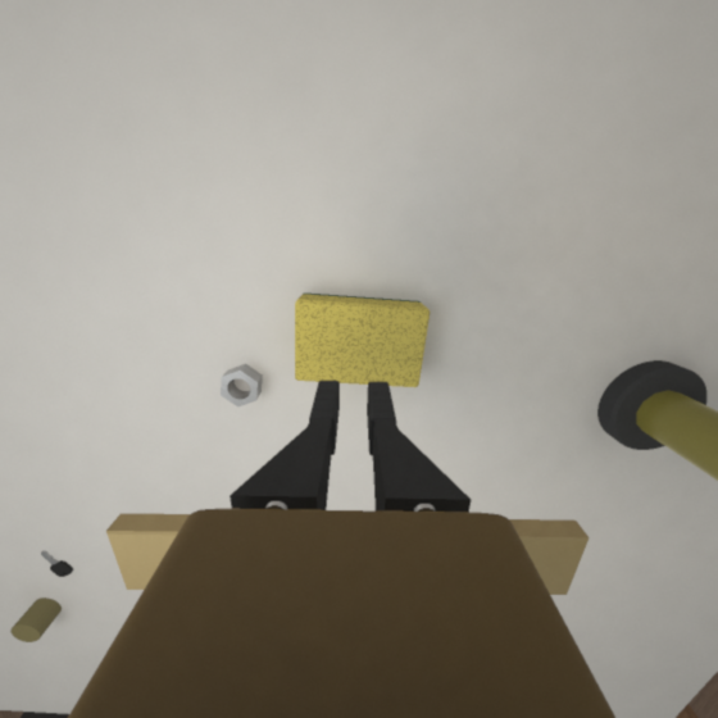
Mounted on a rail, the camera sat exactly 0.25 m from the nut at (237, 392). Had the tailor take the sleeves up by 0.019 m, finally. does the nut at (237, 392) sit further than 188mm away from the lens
yep
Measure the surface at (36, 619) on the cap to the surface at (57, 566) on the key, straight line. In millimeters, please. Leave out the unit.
59
